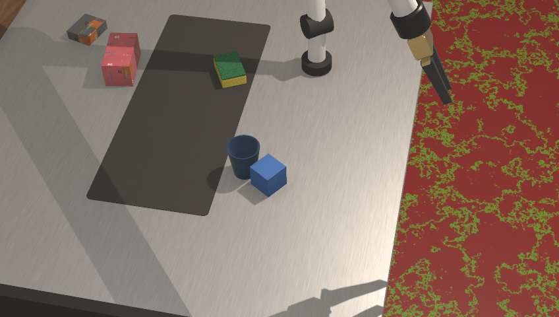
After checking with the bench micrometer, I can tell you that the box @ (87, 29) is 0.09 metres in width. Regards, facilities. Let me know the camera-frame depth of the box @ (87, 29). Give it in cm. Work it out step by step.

Actual span = 9.0 cm, as given
Opposite edges: (75, 40), (99, 17)
Span in pixels = √((99 − 75)² + (40 − 17)²) = 33 px
Focal length ≈ 880 px
Depth = focal length × actual span / span in pixels = 880 × 9.0 / 33 = 240.0 cm
